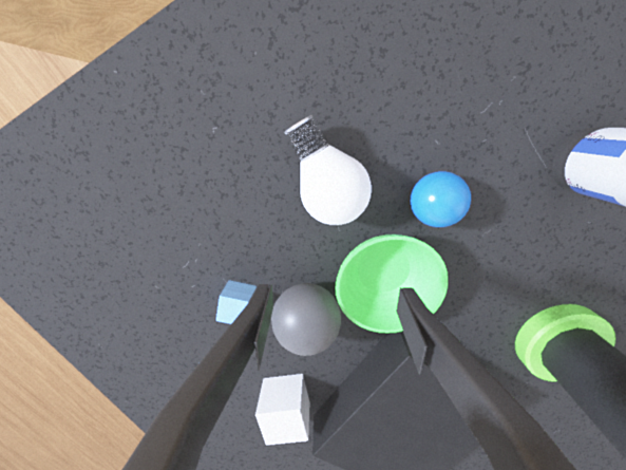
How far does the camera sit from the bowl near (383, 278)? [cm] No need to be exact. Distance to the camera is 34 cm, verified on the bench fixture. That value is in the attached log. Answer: 34 cm.
